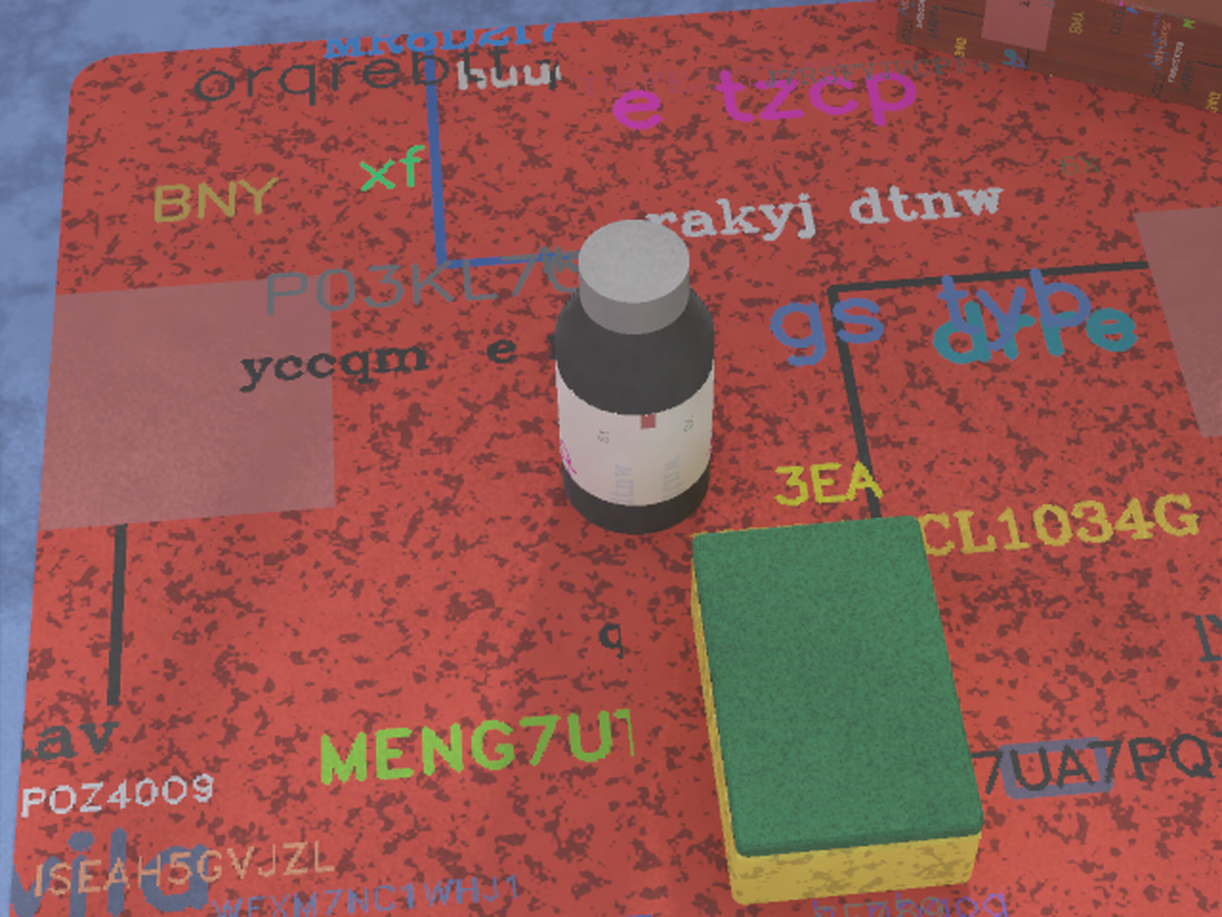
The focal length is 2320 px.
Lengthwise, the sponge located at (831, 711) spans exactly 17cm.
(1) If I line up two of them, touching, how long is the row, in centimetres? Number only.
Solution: 34
